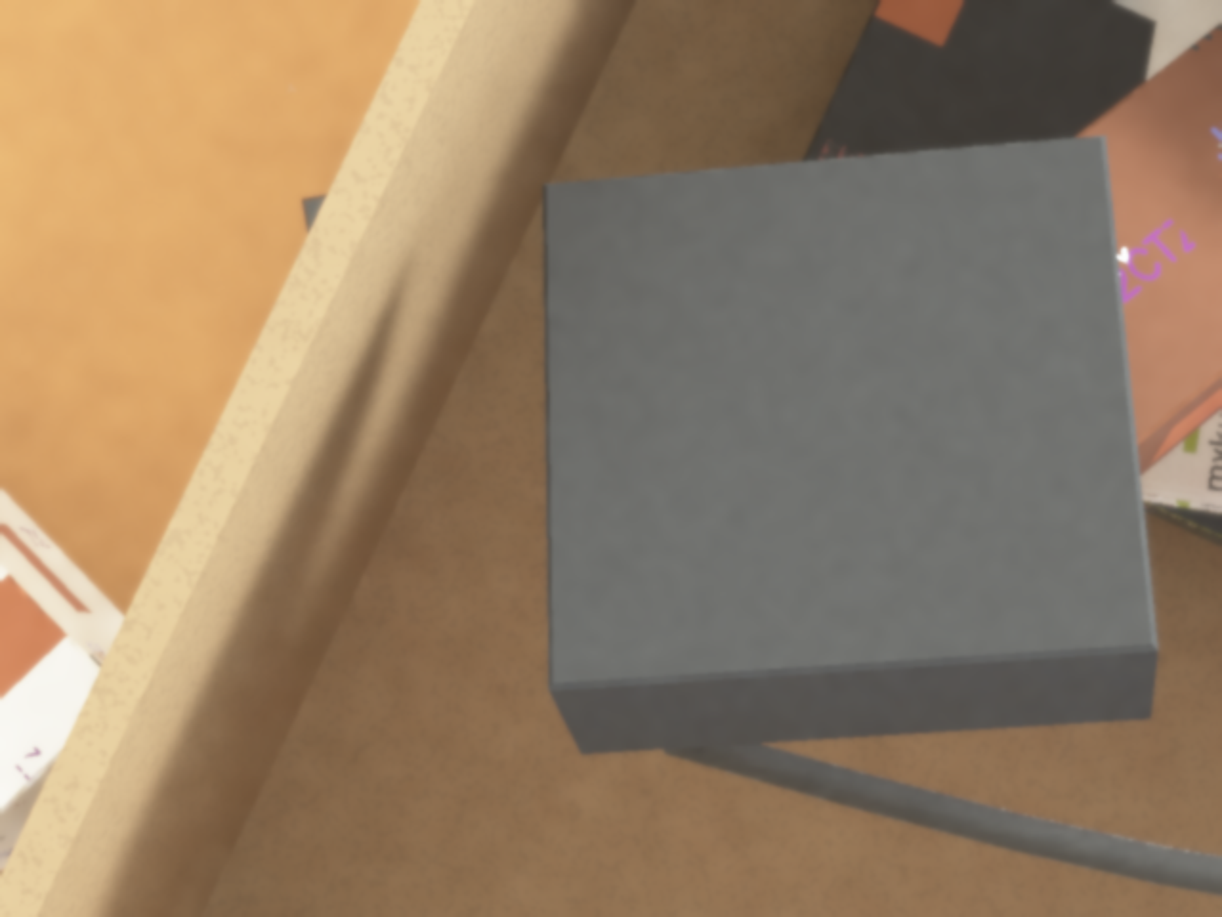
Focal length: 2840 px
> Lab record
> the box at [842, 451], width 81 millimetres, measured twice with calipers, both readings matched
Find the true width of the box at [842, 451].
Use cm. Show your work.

Physical size ≈ 8.1 cm, as given
No estimate is needed, so the answer is 8.1 cm.
